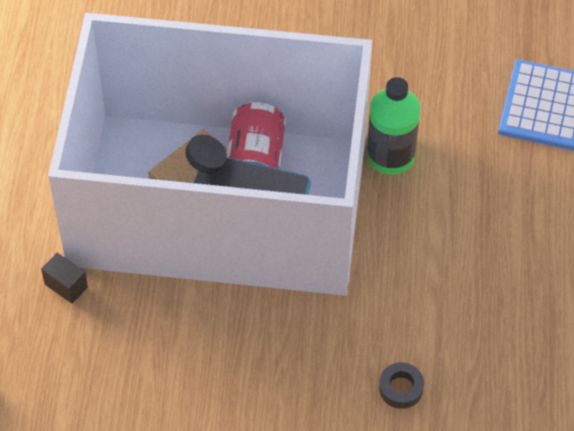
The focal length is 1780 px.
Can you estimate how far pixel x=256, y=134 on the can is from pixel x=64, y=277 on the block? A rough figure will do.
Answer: 1 ft
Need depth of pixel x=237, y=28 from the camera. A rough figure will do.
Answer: 8 ft
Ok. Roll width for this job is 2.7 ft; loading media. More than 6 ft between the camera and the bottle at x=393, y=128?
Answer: yes
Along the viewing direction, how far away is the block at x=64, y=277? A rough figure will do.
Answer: 8 ft
